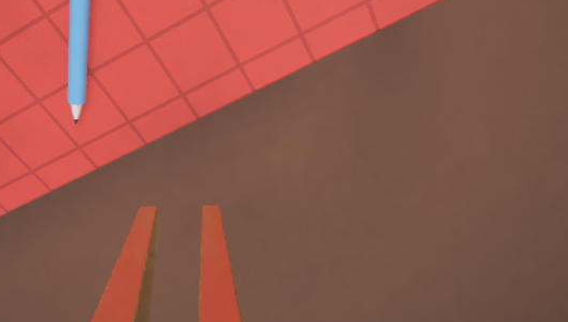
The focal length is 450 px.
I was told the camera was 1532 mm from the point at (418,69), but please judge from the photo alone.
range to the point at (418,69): 1175 mm
